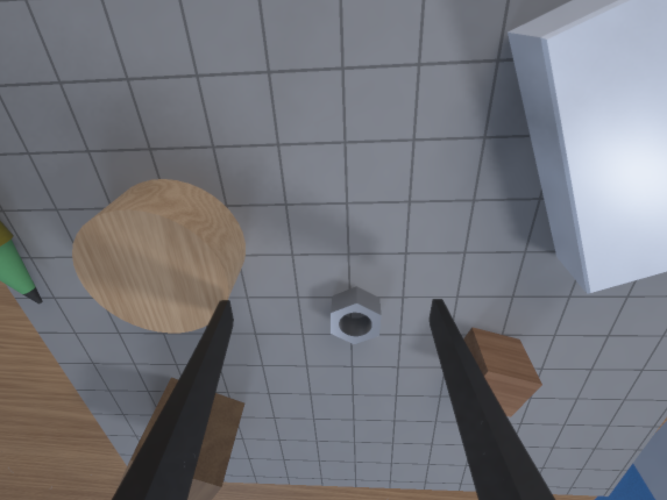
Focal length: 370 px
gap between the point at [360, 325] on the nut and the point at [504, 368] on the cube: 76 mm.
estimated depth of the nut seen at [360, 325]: 204 mm
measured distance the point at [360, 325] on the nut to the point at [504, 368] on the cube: 76 mm
